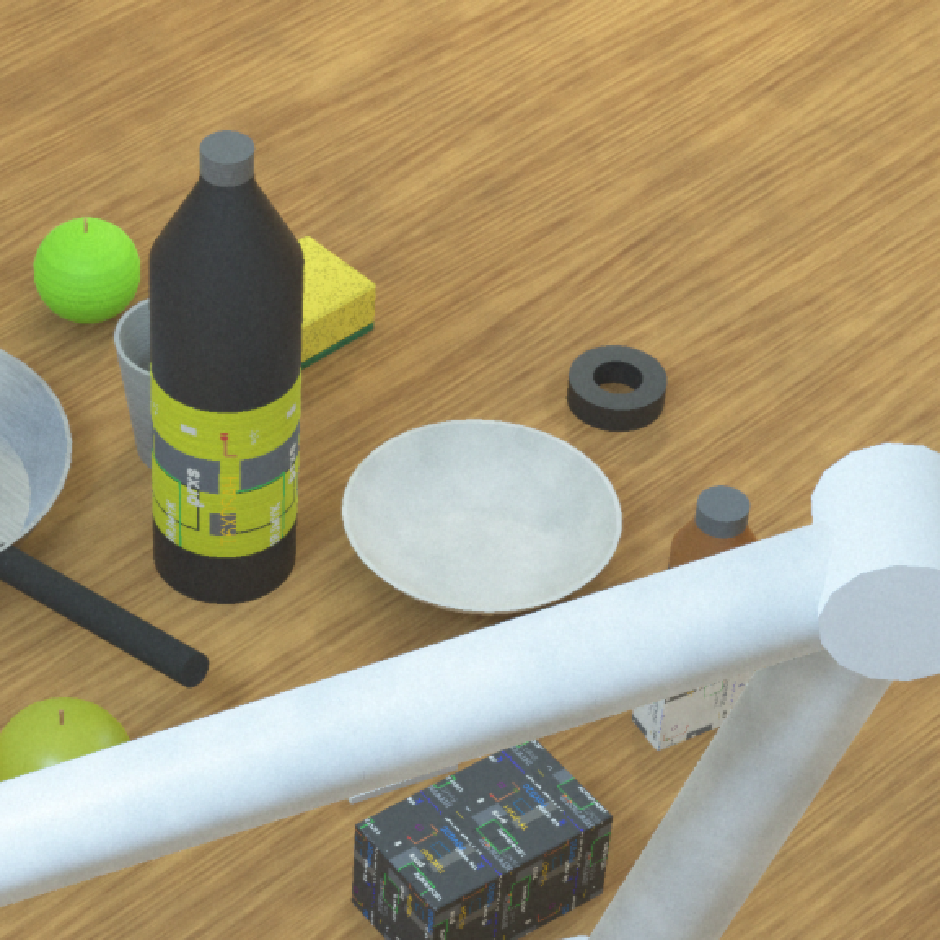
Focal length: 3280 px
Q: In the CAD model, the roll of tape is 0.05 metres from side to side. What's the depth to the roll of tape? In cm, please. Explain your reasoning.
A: Real span = 5.0 cm (your figure)
Edges: (567, 388), (665, 388)
Span in the image = 665 - 567 = 98 px
Depth = focal length * real span / span in the image = 3280 * 5.0 / 98 = 167.3 cm
